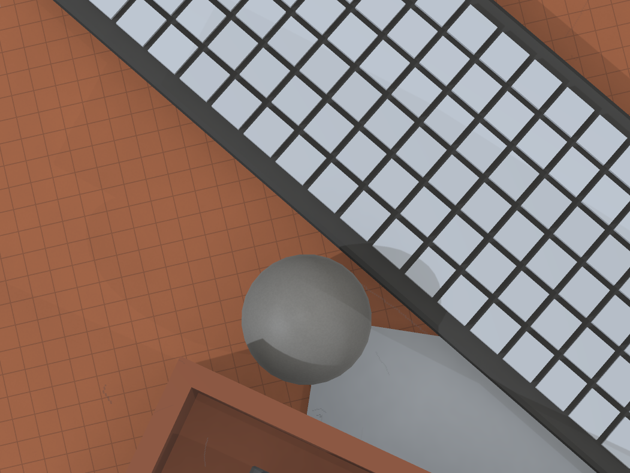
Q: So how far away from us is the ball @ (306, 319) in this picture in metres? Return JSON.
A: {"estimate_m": 0.861}
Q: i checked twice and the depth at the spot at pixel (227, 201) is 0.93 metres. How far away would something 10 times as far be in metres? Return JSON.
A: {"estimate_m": 9.3}
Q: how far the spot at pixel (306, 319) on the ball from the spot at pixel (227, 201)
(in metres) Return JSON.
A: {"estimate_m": 0.09}
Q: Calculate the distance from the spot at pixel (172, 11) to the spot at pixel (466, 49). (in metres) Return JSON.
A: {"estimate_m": 0.134}
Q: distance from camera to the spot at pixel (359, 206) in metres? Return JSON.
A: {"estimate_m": 0.911}
